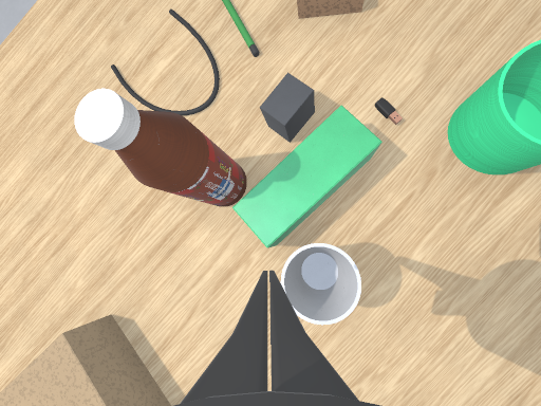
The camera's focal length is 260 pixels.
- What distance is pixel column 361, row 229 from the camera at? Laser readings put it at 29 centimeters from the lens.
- 29 centimeters
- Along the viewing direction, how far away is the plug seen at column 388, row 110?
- about 29 centimeters
